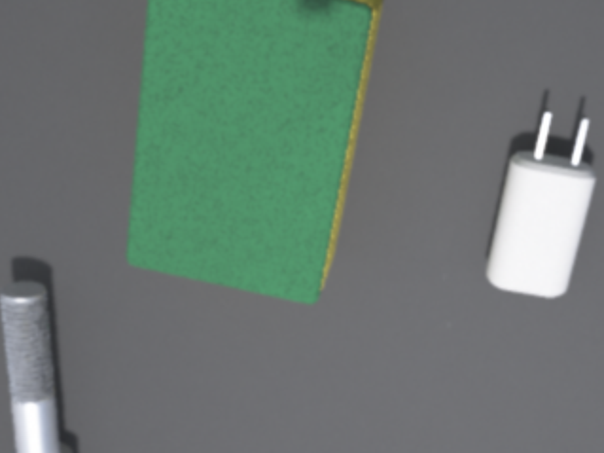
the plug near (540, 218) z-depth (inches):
11.3
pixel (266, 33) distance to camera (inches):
10.3
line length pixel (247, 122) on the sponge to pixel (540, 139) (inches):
3.8
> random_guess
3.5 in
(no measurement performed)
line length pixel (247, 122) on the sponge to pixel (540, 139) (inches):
3.8
